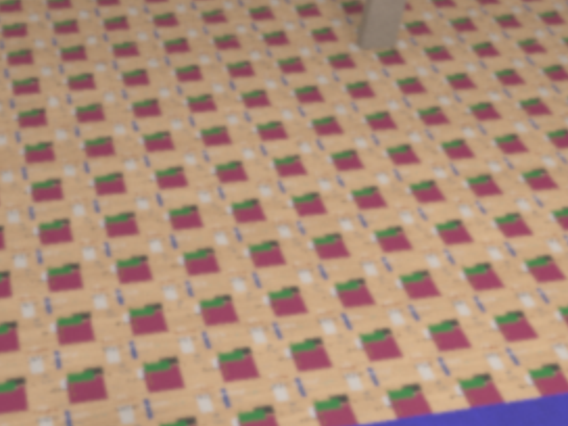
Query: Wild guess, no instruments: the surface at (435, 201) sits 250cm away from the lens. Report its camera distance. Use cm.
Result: 239.2cm
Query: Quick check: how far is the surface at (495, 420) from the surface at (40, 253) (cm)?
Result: 157.4cm
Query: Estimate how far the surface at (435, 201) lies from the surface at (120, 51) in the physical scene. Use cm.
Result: 106cm
